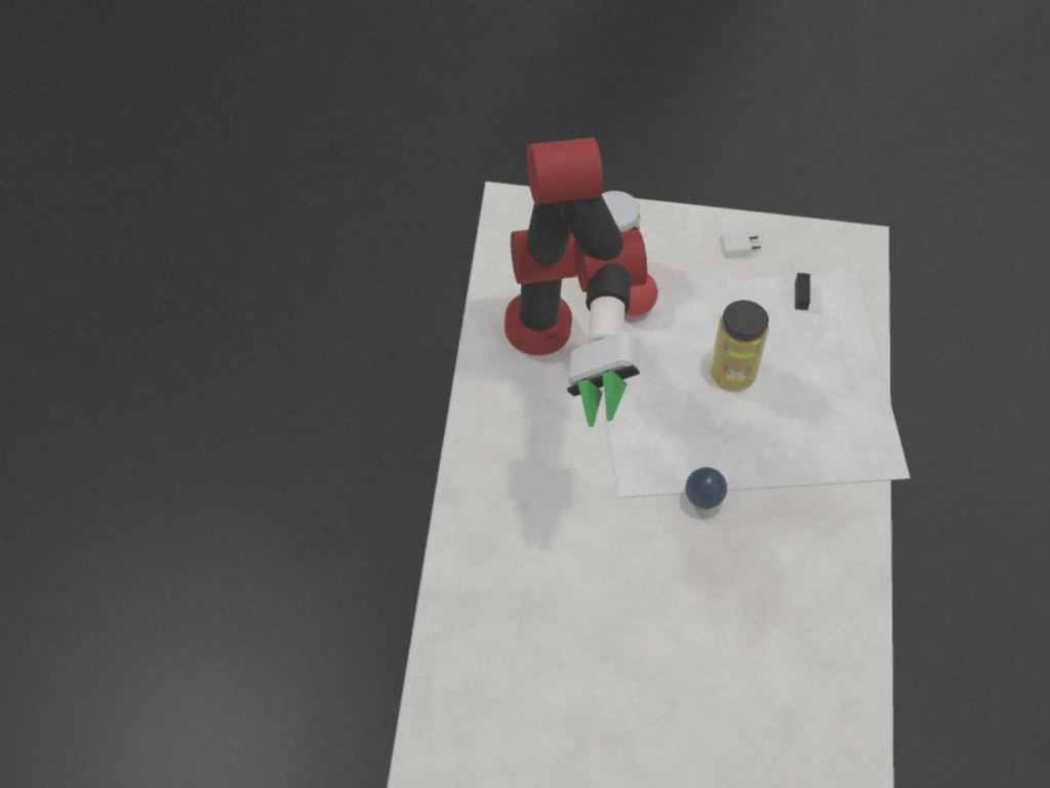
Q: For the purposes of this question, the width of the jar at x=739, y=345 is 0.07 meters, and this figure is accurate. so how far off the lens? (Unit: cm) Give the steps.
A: Physical size = 7.0 cm (from the question)
Endpoints: (716, 339), (762, 350)
Apparent size = √((762 - 716)² + (350 - 339)²) = 47 px
Focal length ≈ 1790 px
Depth = focal length × physical size / apparent size = 1790 × 7.0 / 47 = 266.6 cm
